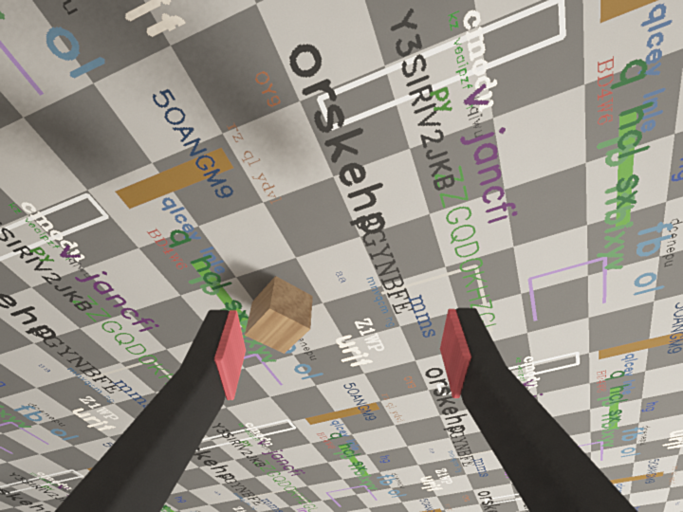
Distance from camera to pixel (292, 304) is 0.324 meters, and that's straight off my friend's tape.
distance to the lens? 0.324 meters
